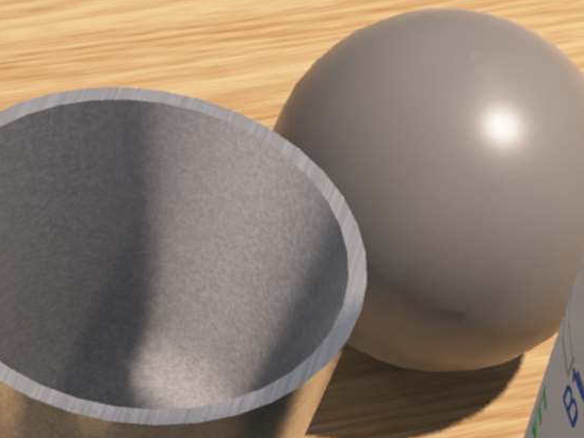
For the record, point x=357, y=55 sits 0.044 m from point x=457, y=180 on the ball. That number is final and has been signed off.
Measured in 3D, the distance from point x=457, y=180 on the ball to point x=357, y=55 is 0.044 m.
